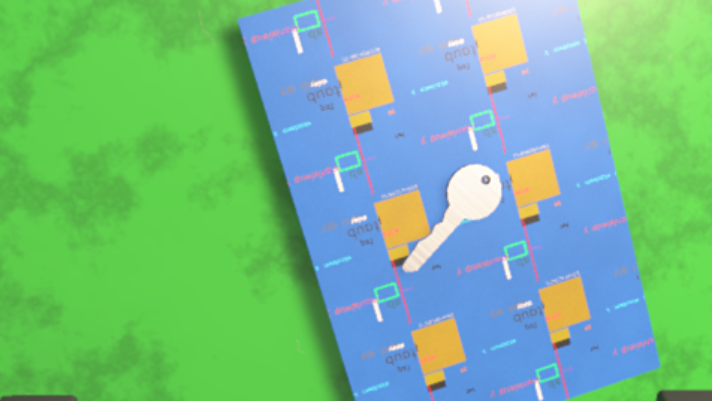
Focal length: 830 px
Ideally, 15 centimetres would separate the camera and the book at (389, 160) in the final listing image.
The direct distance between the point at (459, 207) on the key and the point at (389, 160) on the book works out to 3.3 centimetres.
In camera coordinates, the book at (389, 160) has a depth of 31.6 centimetres.
